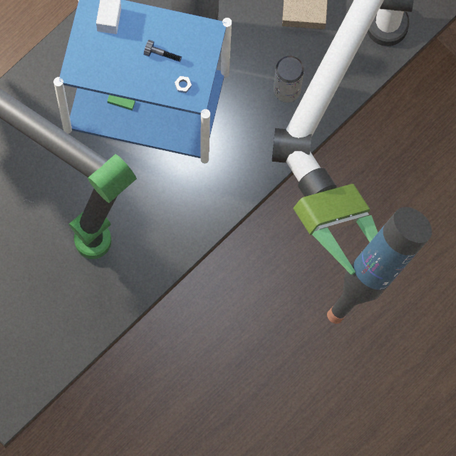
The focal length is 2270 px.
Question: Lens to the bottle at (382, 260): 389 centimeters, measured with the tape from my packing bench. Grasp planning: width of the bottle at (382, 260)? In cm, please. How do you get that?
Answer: Distance = 389.0 cm, as given
Edge pixels: (360, 253), (392, 281)
Size in pixels = sqrt((392 - 360)^2 + (281 - 253)^2) = 43 px
Physical size = distance * size in pixels / focal length = 389.0 * 43 / 2270 = 7.4 cm
